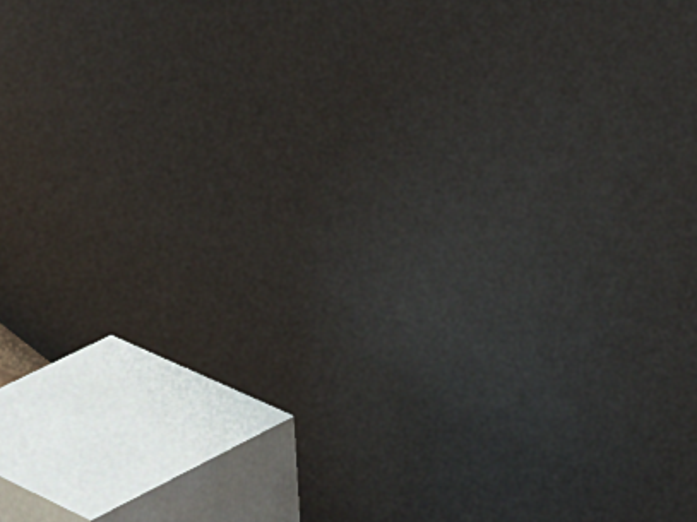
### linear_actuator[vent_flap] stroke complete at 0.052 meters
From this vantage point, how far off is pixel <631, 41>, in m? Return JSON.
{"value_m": 0.625}

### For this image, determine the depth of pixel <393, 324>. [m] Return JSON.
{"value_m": 0.718}

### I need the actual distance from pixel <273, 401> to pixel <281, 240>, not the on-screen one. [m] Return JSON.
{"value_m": 0.038}

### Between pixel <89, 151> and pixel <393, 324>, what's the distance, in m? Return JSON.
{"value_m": 0.114}

